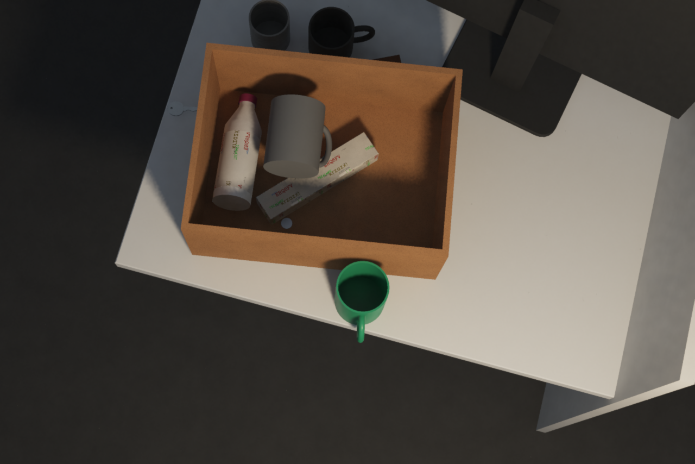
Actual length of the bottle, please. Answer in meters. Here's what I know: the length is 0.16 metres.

0.16m

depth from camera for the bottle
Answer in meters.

1.41m

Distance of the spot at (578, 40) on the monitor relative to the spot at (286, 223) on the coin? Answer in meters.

0.44m

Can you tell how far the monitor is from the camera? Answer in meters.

1.34m

